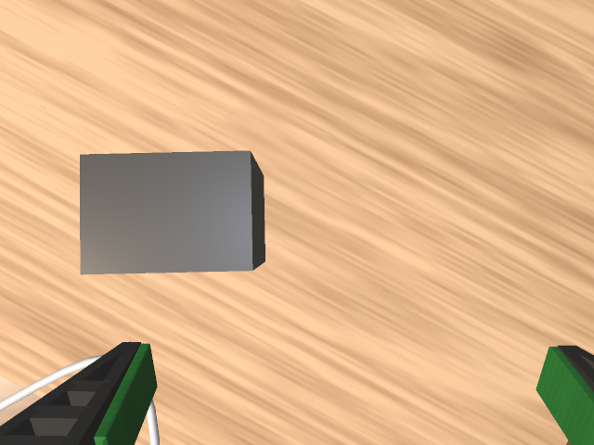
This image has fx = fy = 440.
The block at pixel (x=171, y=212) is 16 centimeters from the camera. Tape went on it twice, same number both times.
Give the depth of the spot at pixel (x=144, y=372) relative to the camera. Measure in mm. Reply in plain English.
Depth: 85 millimeters.

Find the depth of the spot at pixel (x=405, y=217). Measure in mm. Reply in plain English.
It's 224 millimeters away.

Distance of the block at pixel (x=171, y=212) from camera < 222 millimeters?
Yes.

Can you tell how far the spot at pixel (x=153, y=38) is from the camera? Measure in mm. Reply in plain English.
Depth: 228 millimeters.

